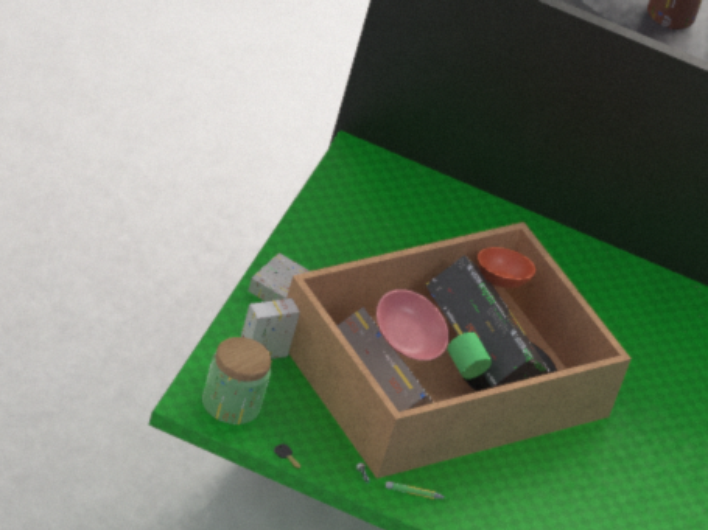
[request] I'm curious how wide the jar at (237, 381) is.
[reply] 8 centimetres
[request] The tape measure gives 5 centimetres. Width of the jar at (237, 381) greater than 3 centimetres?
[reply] yes
